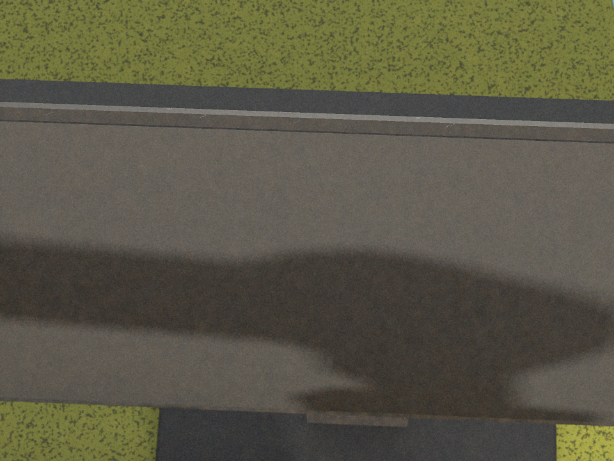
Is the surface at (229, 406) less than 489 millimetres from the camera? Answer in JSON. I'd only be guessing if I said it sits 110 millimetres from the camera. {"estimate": false}
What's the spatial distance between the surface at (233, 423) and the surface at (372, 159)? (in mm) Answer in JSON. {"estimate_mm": 405}
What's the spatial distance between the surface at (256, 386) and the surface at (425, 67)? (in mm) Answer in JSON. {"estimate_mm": 284}
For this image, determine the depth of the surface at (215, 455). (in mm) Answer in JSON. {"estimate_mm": 749}
